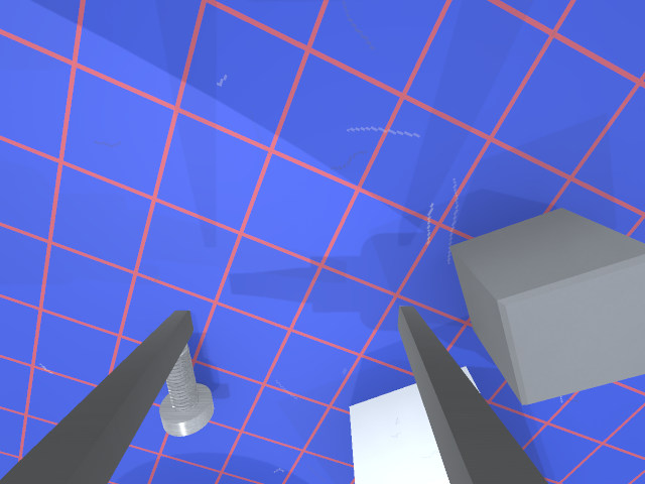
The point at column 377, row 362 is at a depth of 5.3 in.
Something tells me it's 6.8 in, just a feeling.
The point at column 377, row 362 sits 5.3 in from the camera.
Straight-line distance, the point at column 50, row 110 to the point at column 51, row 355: 3.8 in.
